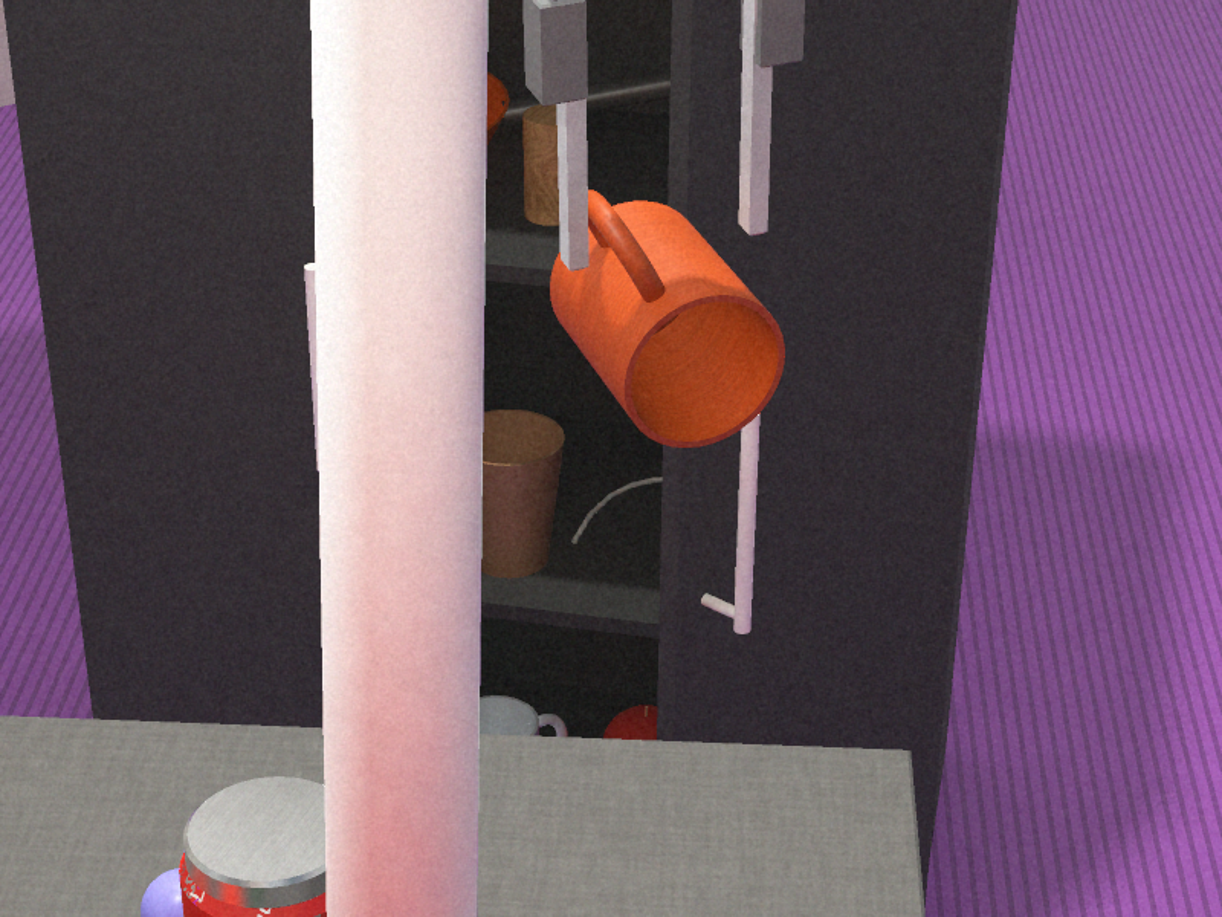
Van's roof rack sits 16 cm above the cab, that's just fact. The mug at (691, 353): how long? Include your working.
Distance ~ 100.1 cm
Endpoints: (588, 239), (749, 421)
Size in the image = sqrt((749 - 588)**2 + (421 - 239)**2) = 243 px
Focal length ~ 2420 px
Actual size = distance * size in the image / focal length = 100.1 * 243 / 2420 = 10.1 cm
